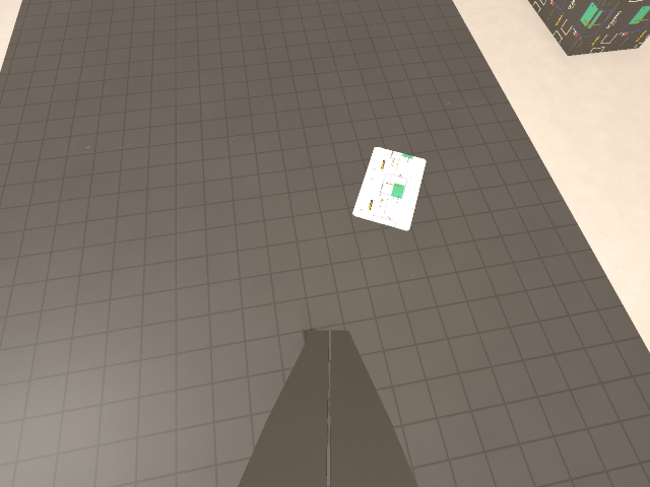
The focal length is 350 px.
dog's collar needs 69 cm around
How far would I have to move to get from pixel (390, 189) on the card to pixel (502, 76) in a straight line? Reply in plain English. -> The Euclidean distance from pixel (390, 189) on the card to pixel (502, 76) measures 134.4 cm.
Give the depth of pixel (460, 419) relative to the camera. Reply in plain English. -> The distance between the lens and pixel (460, 419) is 25.3 cm.
